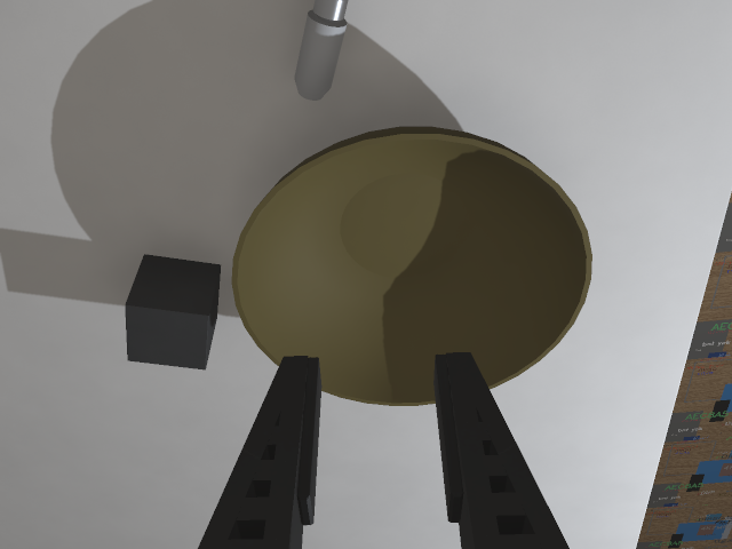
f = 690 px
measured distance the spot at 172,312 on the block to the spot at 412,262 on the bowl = 0.148 m
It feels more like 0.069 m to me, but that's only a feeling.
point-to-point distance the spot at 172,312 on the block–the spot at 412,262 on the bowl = 0.148 m
